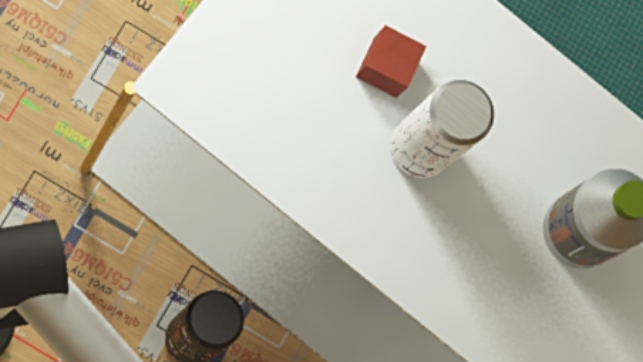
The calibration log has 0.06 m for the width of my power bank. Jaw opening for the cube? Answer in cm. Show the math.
Depth ≈ 191.7 cm
Endpoints: (368, 50), (413, 72)
Size in the image = √((413 − 368)² + (72 − 50)²) = 50 px
Focal length ≈ 2320 px
True size = depth × size in the image ÷ focal length = 191.7 × 50 ÷ 2320 = 4.1 cm
